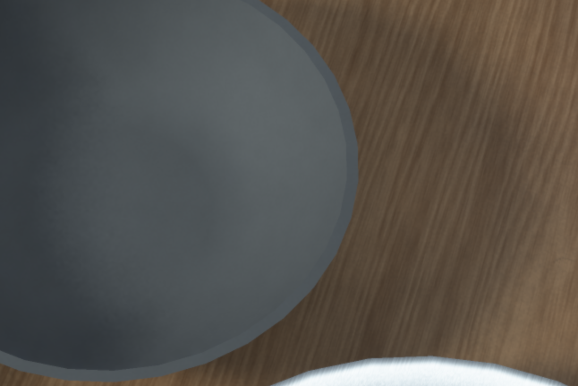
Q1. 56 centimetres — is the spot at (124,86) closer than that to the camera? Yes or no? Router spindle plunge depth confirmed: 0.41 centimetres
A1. Yes.

